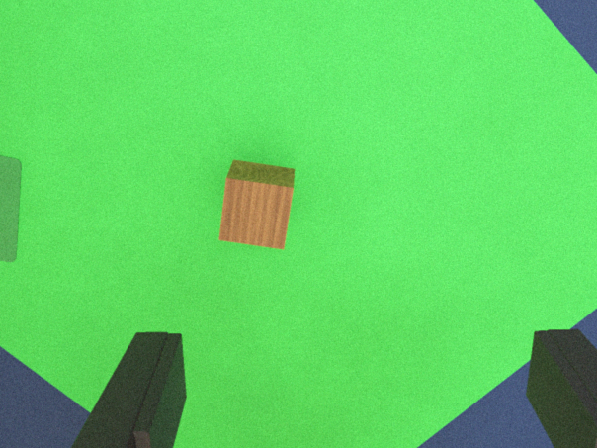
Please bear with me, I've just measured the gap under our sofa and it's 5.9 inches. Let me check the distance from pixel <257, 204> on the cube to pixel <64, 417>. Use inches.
6.9
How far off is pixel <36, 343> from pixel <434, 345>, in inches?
8.1
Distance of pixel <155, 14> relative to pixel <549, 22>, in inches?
6.7
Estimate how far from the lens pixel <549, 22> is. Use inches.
11.3
